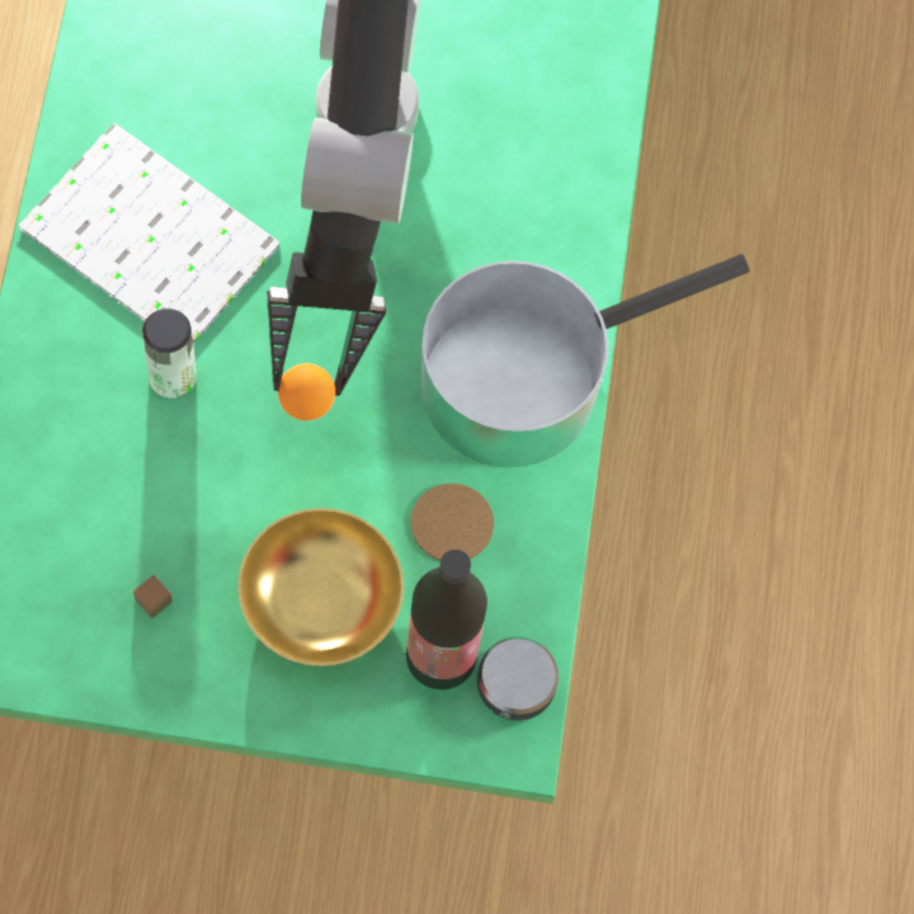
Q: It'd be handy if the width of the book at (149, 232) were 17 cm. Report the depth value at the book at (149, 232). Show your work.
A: Real size ≈ 17.0 cm
Endpoints: (106, 293), (191, 179)
Size in pixels = √((191 − 106)² + (293 − 179)²) = 142 px
Focal length ≈ 2630 px
Distance from the camera = focal length × real size ÷ size in pixels = 2630 × 17.0 ÷ 142 = 314.9 cm
